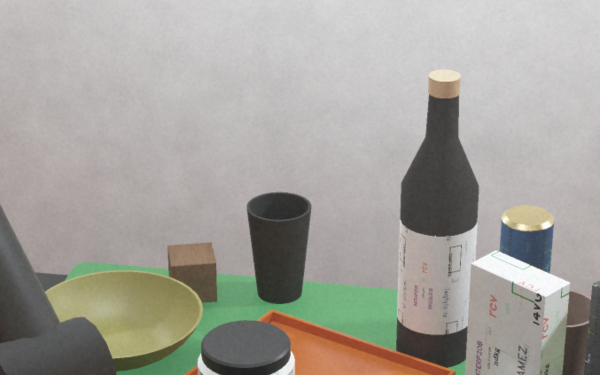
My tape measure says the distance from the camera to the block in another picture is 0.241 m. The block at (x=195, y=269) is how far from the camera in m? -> The distance between the lens and the block at (x=195, y=269) is 1.729 m.
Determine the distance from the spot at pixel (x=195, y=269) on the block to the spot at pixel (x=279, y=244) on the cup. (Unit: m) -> The spot at pixel (x=195, y=269) on the block and the spot at pixel (x=279, y=244) on the cup are 0.096 m apart.
